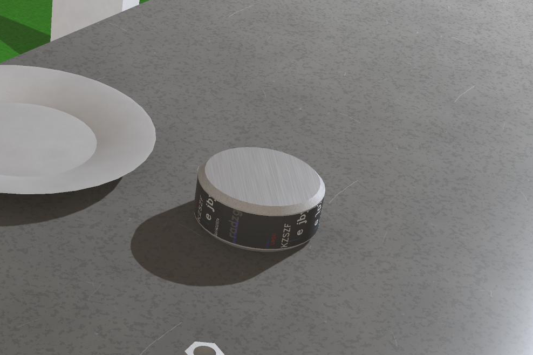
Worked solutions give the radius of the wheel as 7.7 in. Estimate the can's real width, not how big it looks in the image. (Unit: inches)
3.3 in
